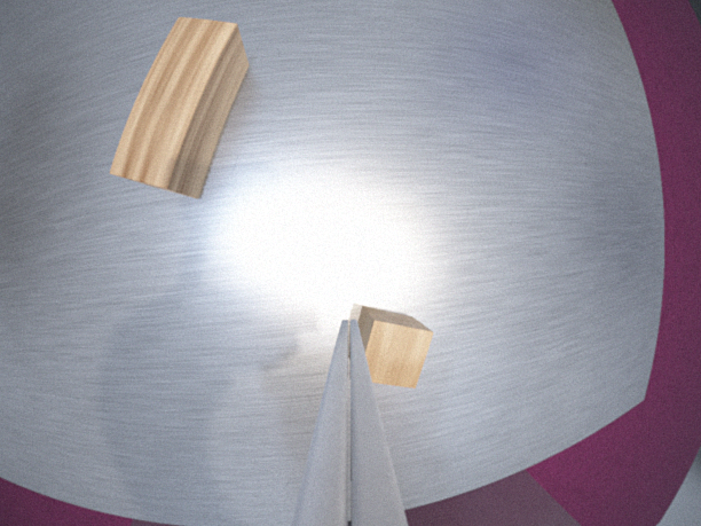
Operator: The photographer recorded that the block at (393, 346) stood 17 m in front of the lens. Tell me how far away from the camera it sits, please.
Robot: That 17 m doesn't fit this picture. I'd estimate 17.3 centimetres.
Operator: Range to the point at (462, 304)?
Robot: approx. 21.7 centimetres
